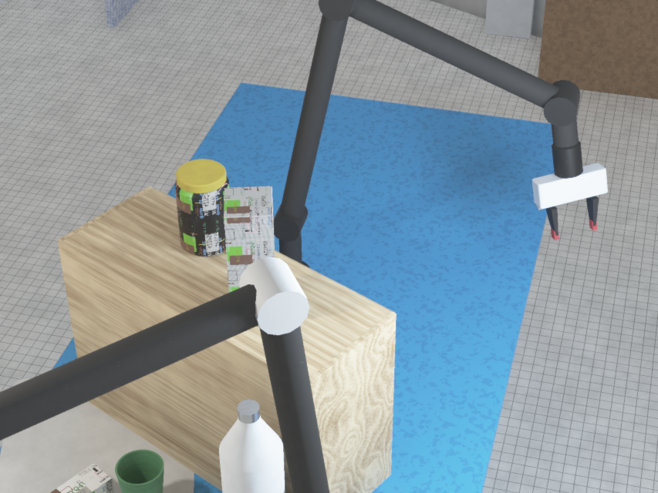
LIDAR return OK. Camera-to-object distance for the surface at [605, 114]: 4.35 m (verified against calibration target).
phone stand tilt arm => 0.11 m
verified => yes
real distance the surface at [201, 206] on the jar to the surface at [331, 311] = 0.25 m.
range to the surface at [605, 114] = 4.35 m.
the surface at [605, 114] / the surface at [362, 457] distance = 2.7 m.
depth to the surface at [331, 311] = 1.83 m.
